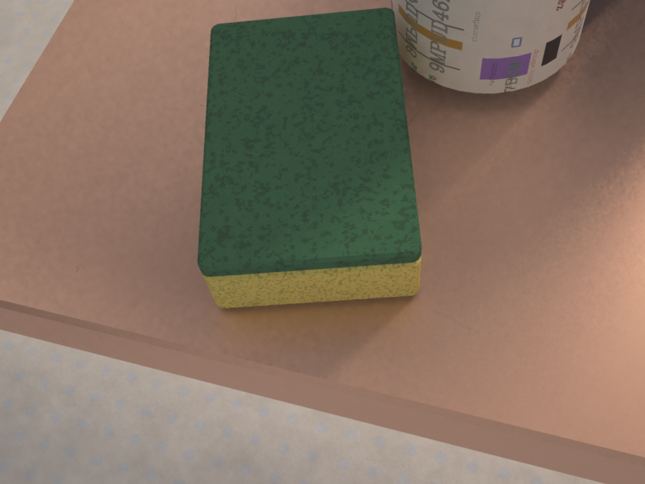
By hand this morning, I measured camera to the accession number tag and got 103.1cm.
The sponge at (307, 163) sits 23.9cm from the camera.
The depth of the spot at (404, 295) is 24.2cm.
